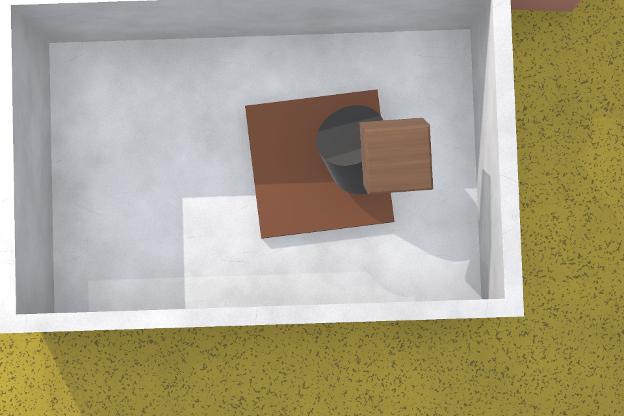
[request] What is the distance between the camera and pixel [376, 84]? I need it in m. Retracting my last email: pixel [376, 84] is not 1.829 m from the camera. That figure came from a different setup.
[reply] 0.932 m.
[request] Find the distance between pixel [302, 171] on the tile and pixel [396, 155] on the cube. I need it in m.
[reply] 0.108 m.
